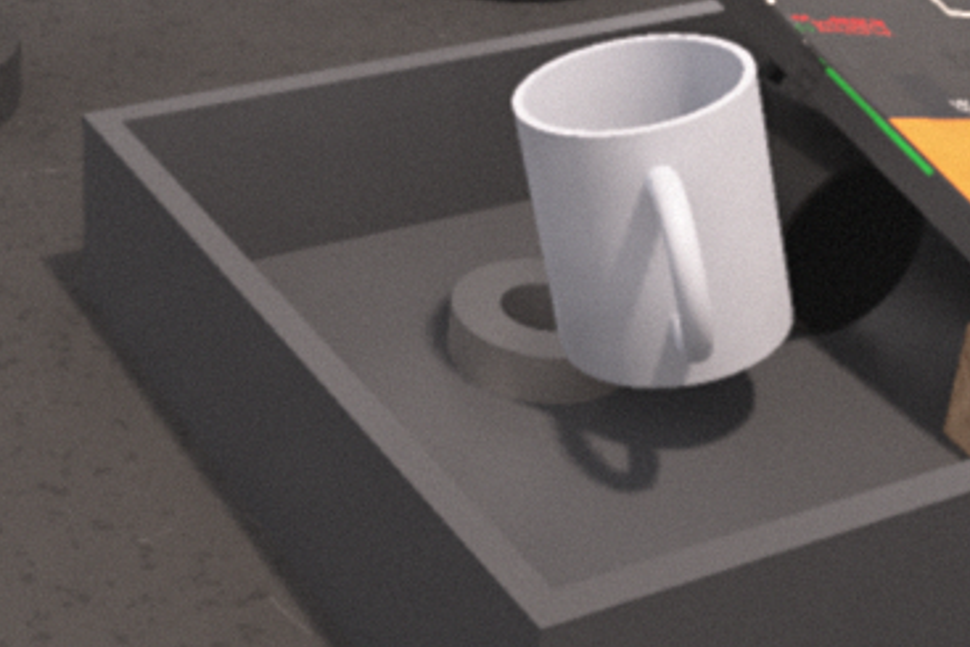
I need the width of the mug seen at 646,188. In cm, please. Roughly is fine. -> 7
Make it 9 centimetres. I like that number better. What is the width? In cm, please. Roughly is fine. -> 7
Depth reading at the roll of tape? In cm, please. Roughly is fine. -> 68
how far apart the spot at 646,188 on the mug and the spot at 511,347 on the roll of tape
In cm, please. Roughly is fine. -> 9
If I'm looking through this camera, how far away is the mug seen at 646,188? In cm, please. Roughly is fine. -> 61
